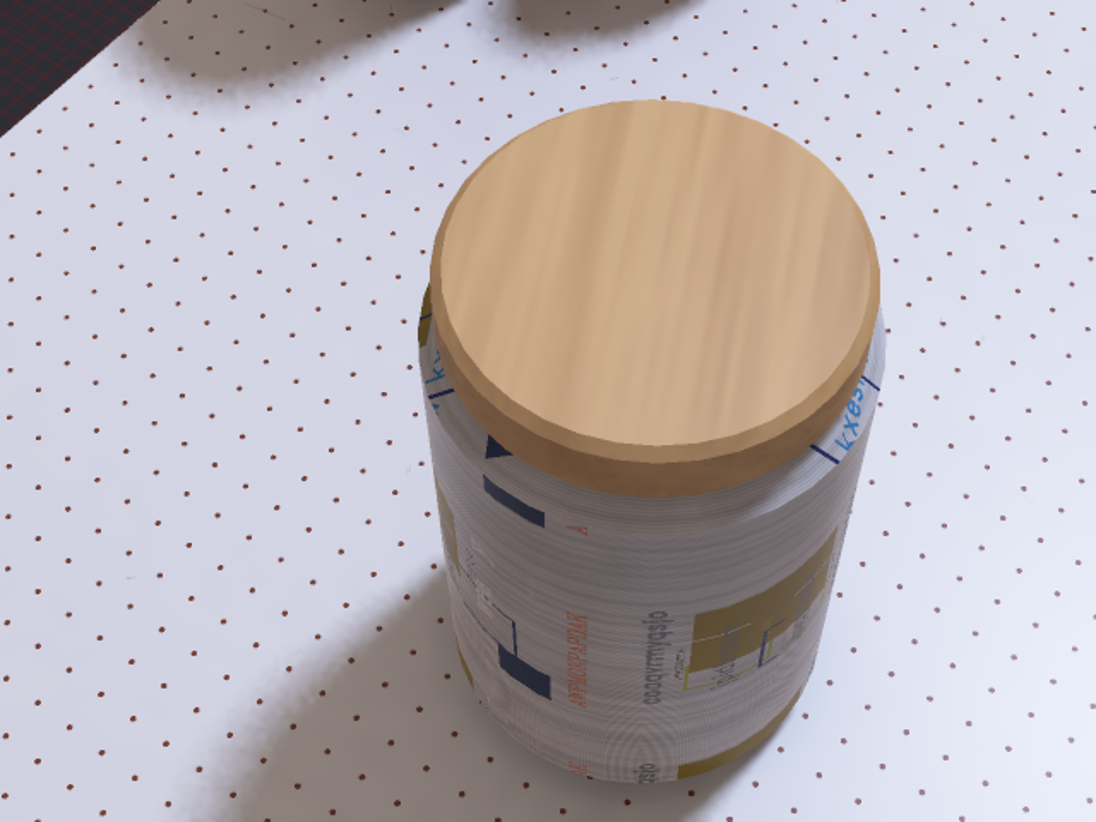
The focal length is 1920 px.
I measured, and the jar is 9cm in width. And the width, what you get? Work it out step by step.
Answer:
True span = 9.0 cm (given)
So the width is 9.0 cm.
